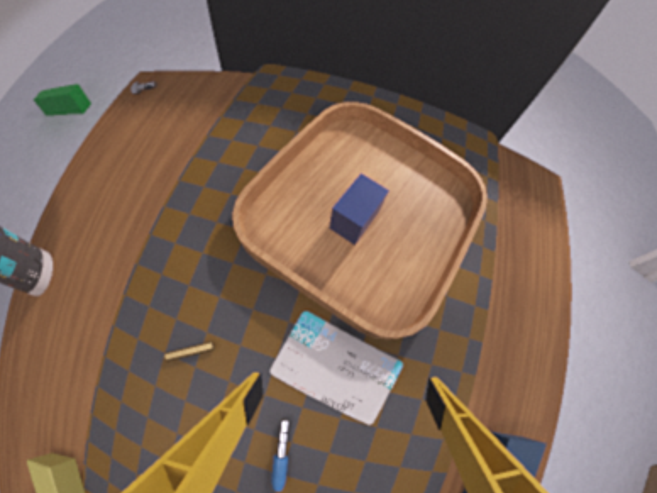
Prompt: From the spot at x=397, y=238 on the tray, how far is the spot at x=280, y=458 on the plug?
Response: 19.5 centimeters

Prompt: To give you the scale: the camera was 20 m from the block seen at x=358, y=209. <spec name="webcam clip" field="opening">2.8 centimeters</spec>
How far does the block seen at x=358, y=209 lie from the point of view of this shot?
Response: That 20 m doesn't fit this picture. I'd estimate 20.4 centimeters.

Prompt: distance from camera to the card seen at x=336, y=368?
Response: 19.8 centimeters

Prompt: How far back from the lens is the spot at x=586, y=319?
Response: 104.1 centimeters

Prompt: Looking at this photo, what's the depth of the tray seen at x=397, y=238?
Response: 23.6 centimeters

